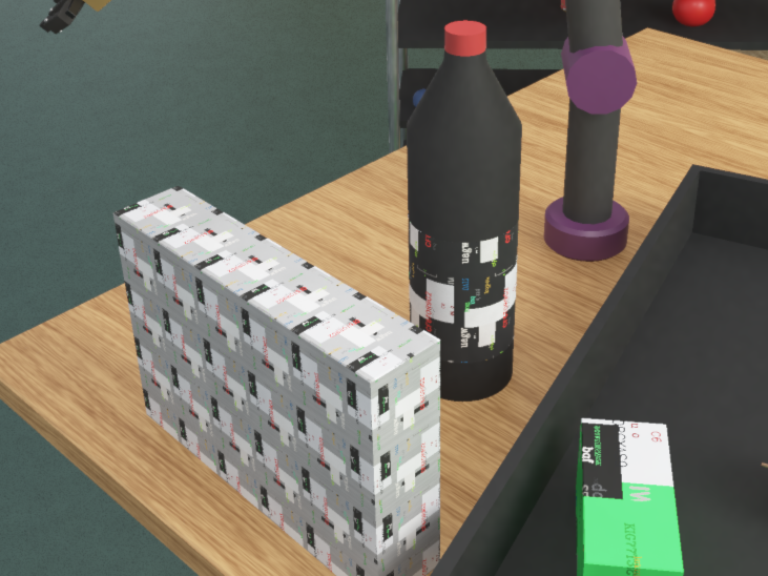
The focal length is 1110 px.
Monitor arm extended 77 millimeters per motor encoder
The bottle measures 85 millimeters across.
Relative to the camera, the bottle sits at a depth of 834 millimeters.
